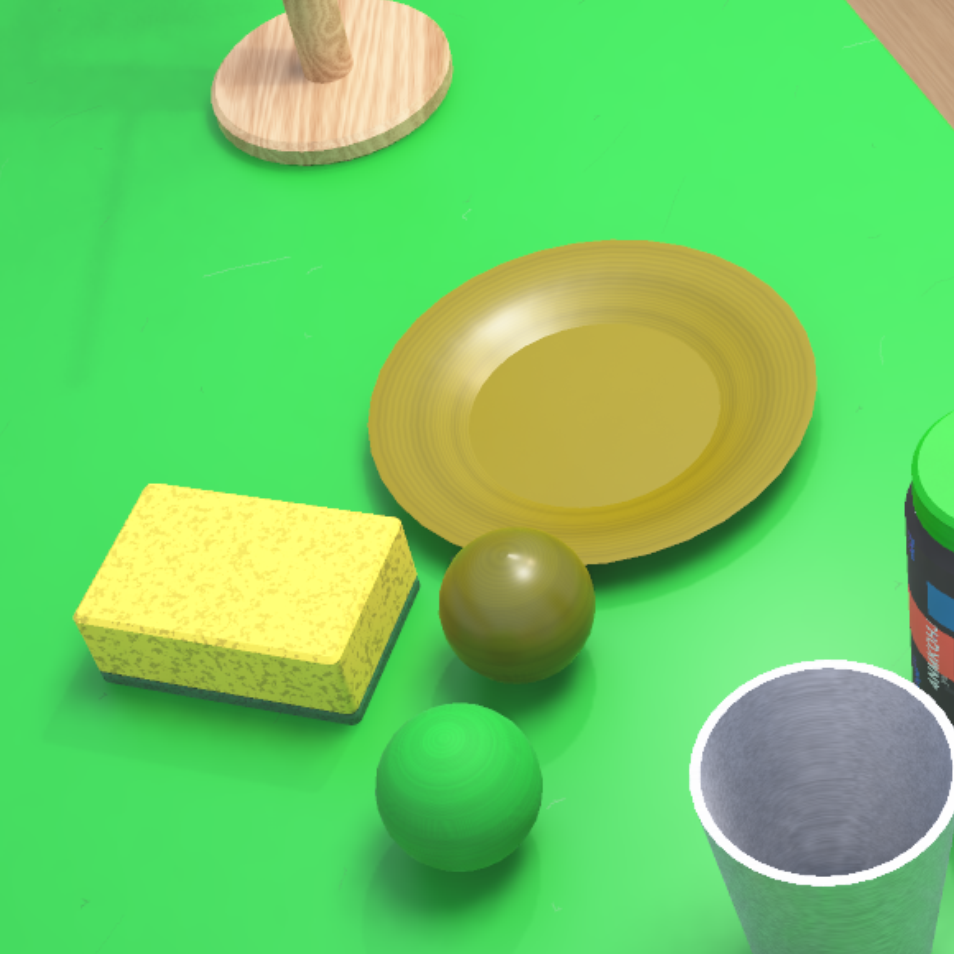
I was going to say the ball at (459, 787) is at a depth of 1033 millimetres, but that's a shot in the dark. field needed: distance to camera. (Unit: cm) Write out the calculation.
Physical size ≈ 5.5 cm
Edge pixels: (400, 845), (517, 728)
Apparent size = sqrt((517 - 400)^2 + (845 - 728)^2) = 165 px
Focal length ≈ 2170 px
Distance = focal length * physical size / apparent size = 2170 * 5.5 / 165 = 72.3 cm
